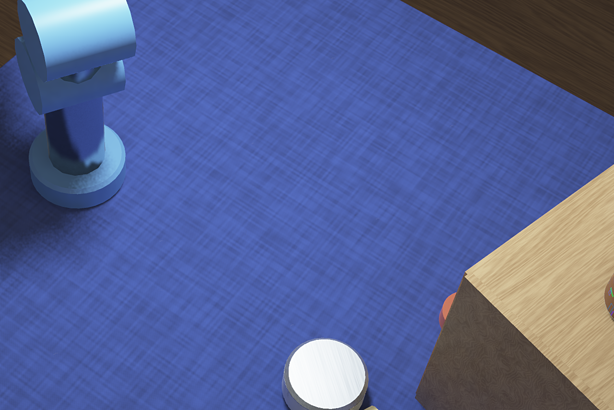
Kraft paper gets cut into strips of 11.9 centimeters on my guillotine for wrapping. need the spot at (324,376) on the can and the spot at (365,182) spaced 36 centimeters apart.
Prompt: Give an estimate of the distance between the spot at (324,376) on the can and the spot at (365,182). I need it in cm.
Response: 27.8

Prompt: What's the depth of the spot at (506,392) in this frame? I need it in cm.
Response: 106.1

